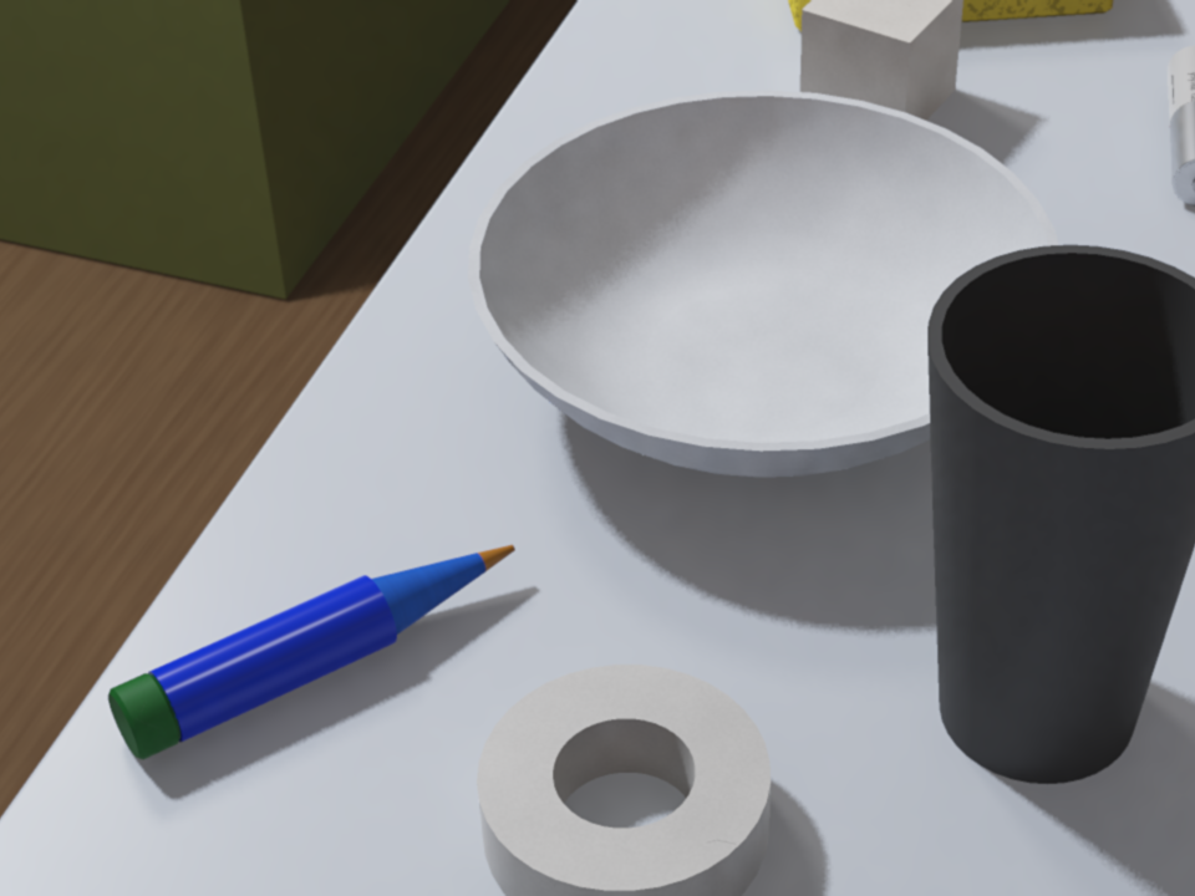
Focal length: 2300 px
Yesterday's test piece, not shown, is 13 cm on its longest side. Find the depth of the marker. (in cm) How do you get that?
Actual size: about 10.7 cm
Edges: (119, 727), (513, 545)
Apparent size = sqrt((513 - 119)^2 + (727 - 545)^2) = 434 px
Distance from the camera = focal length * actual size / apparent size = 2300 * 10.7 / 434 = 56.7 cm
